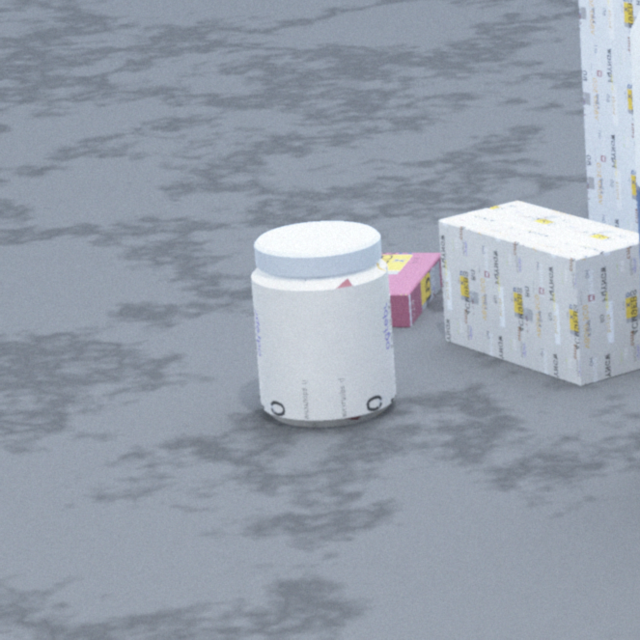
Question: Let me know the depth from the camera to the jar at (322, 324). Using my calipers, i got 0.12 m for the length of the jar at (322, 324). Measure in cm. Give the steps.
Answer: Physical span = 12.0 cm (from the question)
Edges: (315, 222), (331, 426)
Span in pixels = sqrt((331 - 315)^2 + (426 - 222)^2) = 205 px
Focal length ≈ 3210 px
Depth = focal length * physical span / span in pixels = 3210 * 12.0 / 205 = 187.9 cm
